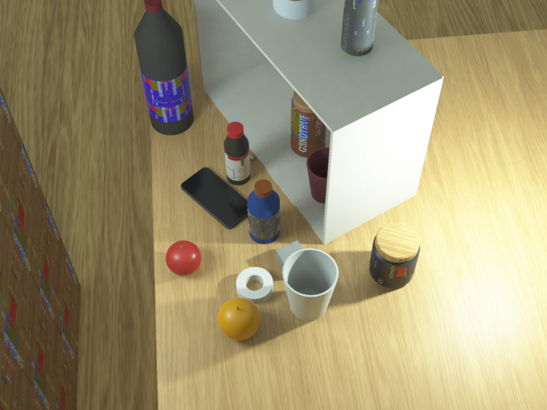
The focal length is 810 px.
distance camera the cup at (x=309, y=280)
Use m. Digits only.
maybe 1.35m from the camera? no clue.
1.41
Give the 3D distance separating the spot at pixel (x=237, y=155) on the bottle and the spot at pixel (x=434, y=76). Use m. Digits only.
0.4
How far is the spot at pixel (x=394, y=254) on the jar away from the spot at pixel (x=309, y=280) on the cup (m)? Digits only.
0.16
